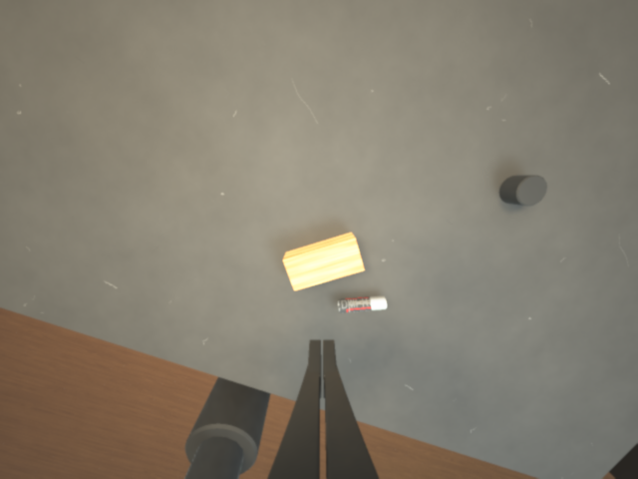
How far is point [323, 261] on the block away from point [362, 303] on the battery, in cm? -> 6.6
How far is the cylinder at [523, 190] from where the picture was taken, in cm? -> 20.6
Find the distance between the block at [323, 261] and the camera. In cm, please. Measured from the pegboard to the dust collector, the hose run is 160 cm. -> 22
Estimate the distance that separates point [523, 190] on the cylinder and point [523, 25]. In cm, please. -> 13.6
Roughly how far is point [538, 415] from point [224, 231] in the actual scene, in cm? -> 45.6
